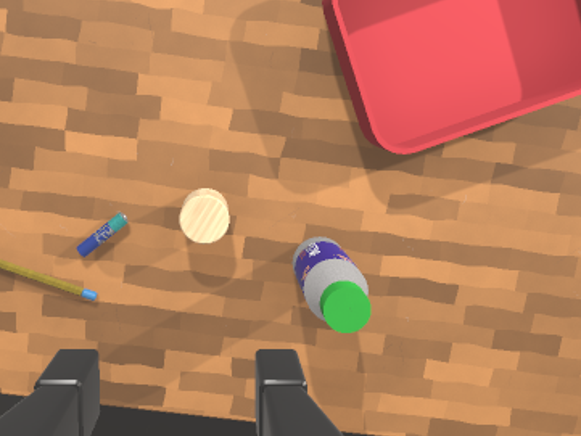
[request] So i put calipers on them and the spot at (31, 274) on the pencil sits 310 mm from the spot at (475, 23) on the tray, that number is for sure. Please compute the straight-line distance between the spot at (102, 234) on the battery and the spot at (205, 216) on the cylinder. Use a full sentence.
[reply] From the spot at (102, 234) on the battery to the spot at (205, 216) on the cylinder it is 67 mm.
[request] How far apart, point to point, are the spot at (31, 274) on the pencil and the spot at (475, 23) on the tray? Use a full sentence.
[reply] The direct distance between the spot at (31, 274) on the pencil and the spot at (475, 23) on the tray works out to 310 mm.
